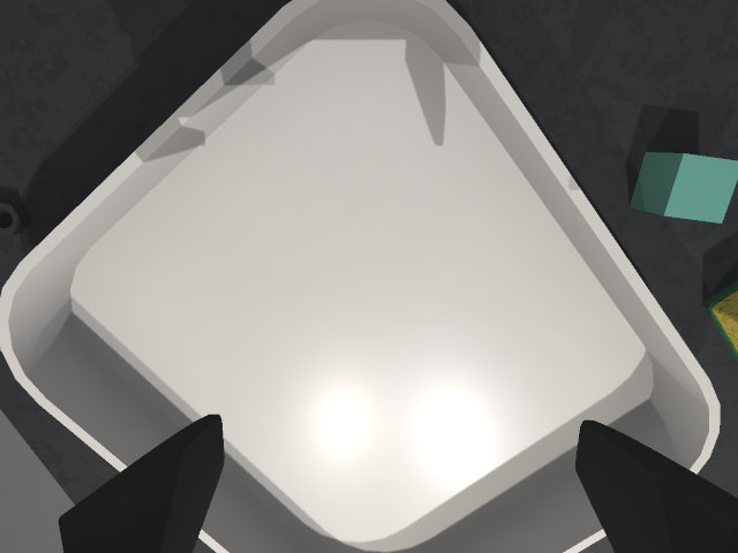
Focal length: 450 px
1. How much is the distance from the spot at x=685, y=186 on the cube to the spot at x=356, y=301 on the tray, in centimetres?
16.8 centimeters
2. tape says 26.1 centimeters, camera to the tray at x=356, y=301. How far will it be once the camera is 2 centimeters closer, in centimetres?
24.1 centimeters
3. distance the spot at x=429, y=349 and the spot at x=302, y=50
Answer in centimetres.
17.8 centimeters
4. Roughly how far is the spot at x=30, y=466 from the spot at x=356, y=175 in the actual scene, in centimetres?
125.5 centimeters
